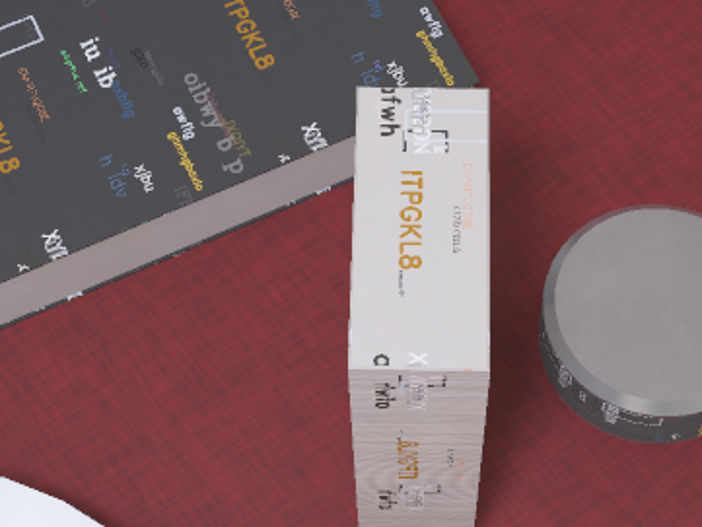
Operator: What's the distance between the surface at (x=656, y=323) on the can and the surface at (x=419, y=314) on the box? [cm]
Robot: About 16.3 cm.
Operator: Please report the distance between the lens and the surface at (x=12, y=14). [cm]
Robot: About 73.3 cm.
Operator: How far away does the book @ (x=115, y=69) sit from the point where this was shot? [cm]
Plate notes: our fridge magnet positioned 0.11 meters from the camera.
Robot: About 72.1 cm.
